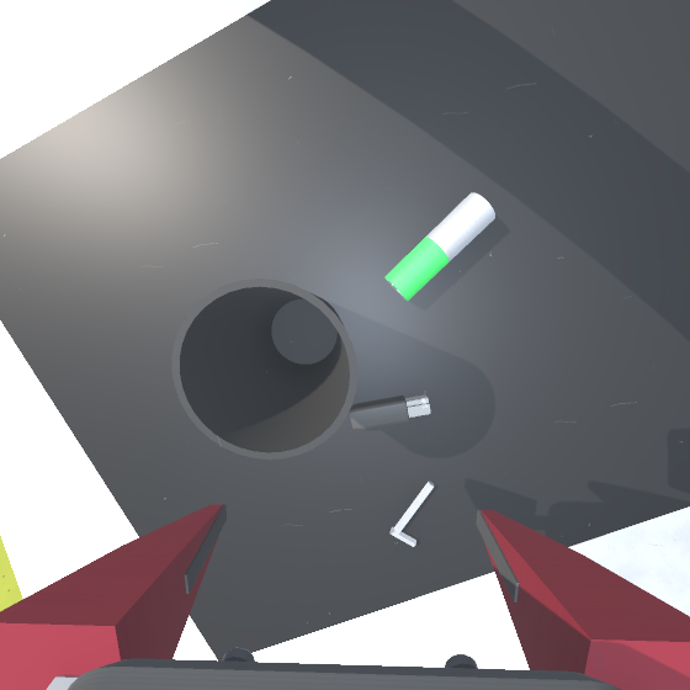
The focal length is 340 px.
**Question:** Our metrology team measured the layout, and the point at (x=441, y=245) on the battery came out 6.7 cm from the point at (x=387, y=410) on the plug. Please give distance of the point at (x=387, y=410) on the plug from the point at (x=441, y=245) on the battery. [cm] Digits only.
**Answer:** 6.7

